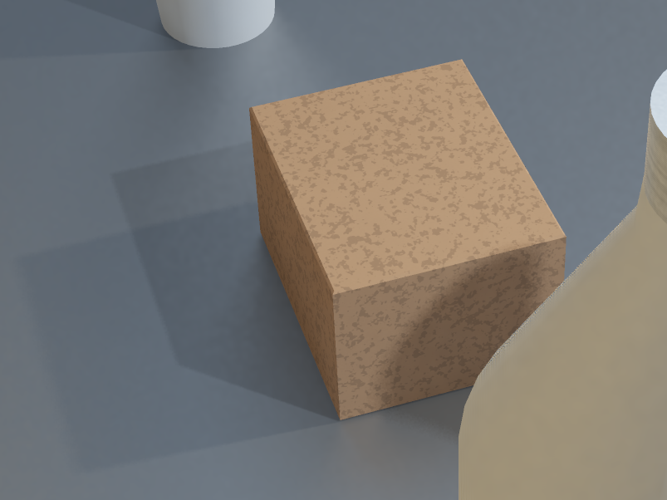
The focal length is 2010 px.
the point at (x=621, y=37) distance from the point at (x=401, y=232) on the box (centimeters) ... 21
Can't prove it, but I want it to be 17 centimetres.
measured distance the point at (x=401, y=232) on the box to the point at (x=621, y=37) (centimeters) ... 21
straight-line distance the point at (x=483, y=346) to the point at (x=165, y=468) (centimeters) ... 11.3
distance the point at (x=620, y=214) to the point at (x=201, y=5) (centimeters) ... 19.3
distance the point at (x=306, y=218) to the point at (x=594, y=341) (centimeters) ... 34
